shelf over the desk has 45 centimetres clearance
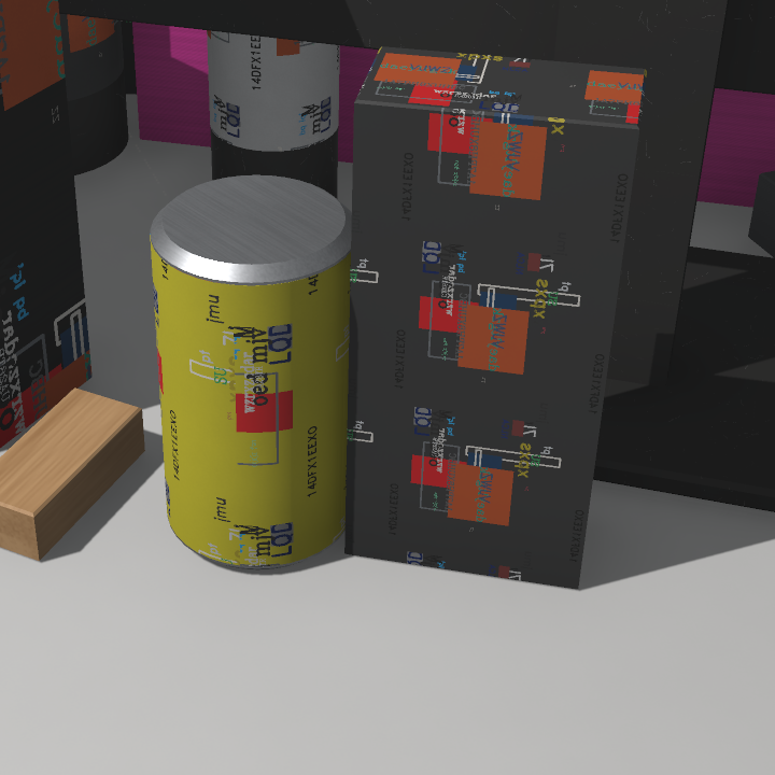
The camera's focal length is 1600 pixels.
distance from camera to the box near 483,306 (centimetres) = 49
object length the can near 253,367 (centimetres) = 13
